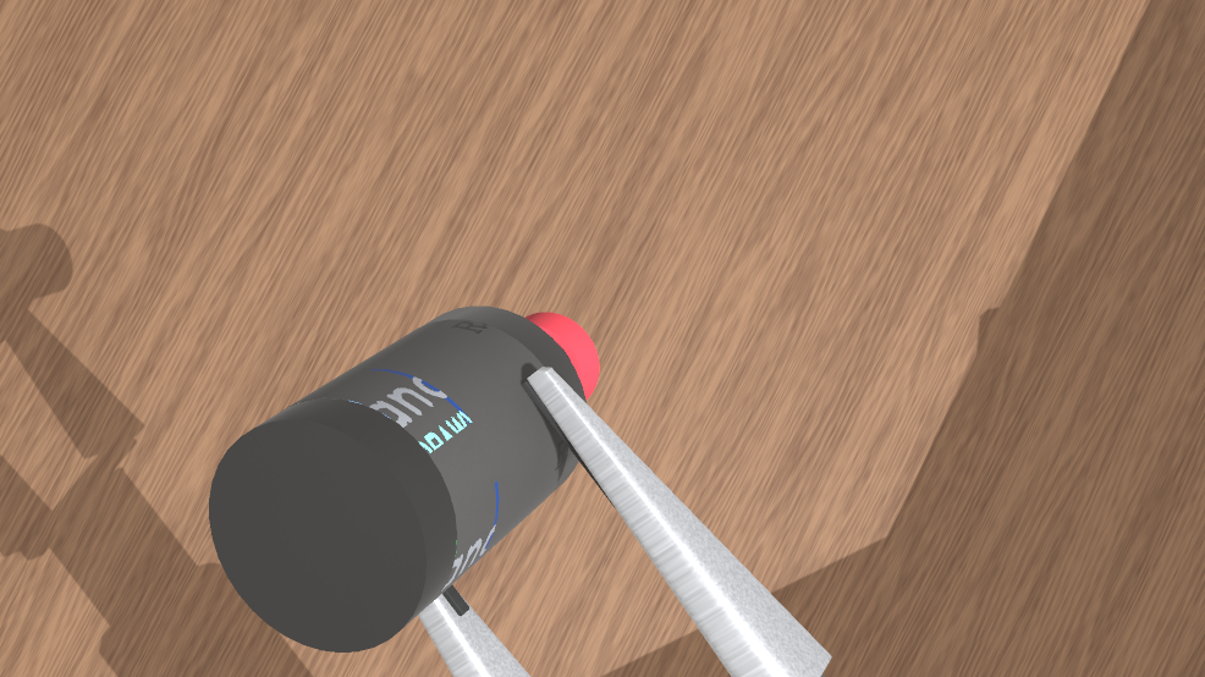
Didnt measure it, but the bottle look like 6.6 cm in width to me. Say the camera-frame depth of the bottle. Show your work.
Physical span ≈ 5.4 cm
Opposite edges: (336, 378), (490, 550)
Span in the image = √((490 − 336)² + (550 − 378)²) = 231 px
Focal length ≈ 1730 px
Distance = focal length × physical span / span in the image = 1730 × 5.4 / 231 = 40.4 cm
